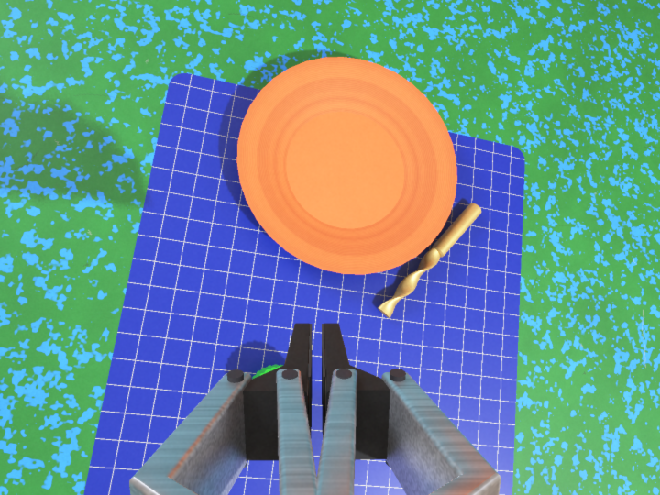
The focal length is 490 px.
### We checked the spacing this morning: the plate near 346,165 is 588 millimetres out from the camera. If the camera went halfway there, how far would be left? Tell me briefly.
That would be 294 millimetres.

